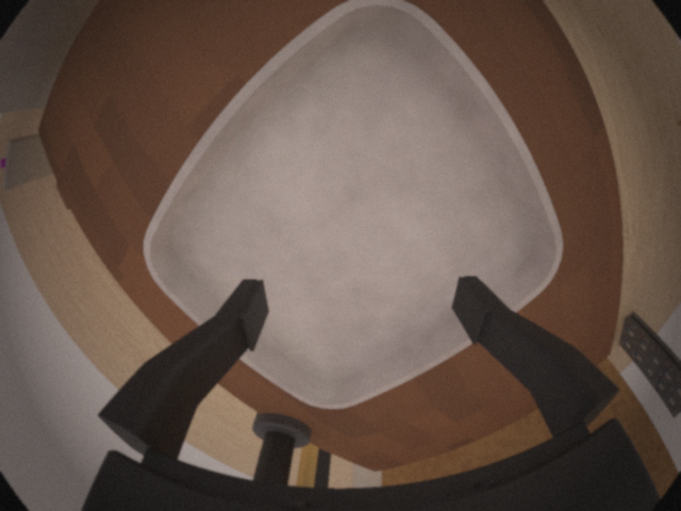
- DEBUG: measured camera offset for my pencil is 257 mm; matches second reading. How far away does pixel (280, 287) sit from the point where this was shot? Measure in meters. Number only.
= 0.203
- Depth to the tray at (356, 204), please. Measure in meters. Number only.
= 0.171
